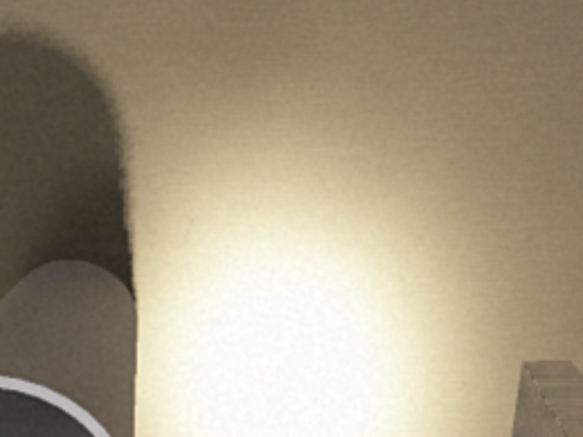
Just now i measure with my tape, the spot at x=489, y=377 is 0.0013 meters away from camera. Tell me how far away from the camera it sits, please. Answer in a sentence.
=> About 0.29 meters, going by the photo. Is 0.0013 meters a typo?
